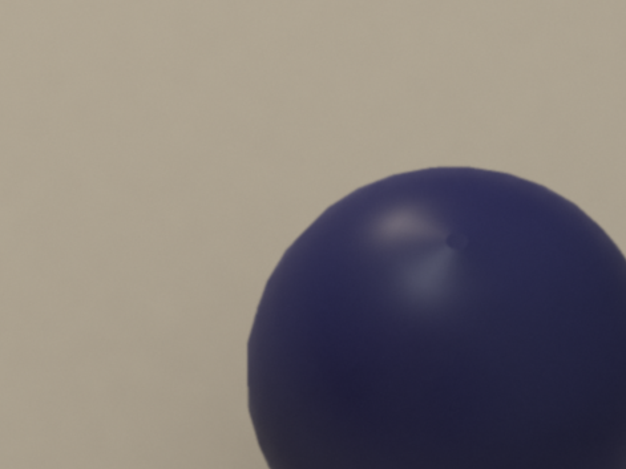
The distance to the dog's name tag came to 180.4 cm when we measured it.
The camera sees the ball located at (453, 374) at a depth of 49 cm.
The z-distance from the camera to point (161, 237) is 55.8 cm.
